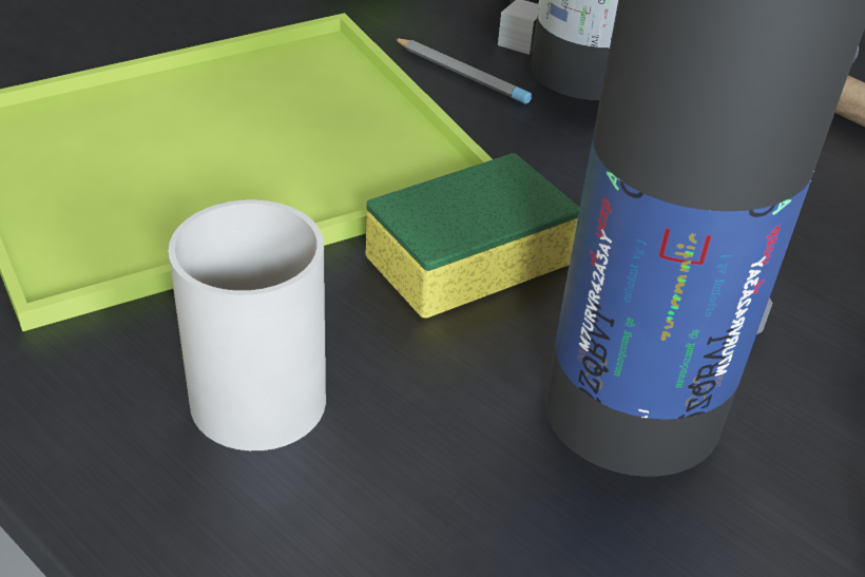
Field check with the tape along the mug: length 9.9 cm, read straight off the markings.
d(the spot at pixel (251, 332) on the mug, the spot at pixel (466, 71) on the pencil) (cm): 32.2
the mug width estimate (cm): 5.5
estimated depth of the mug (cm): 40.5
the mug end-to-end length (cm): 9.9
